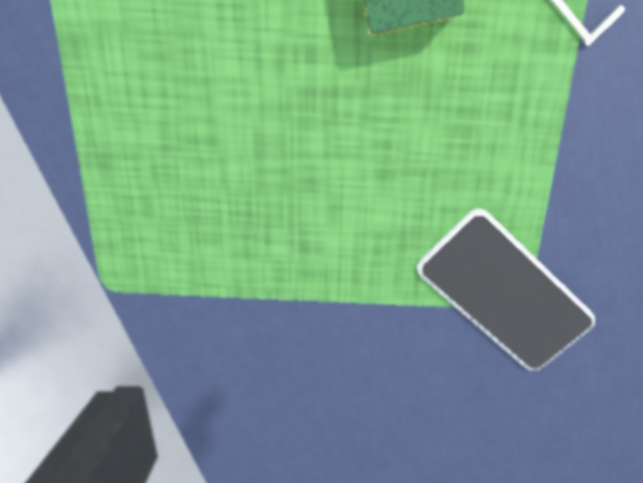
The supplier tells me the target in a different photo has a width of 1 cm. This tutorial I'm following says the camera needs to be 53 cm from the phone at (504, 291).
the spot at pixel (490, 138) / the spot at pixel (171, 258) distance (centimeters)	27
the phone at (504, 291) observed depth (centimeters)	40
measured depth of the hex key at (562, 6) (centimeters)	34
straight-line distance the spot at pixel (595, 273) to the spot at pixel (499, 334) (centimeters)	9
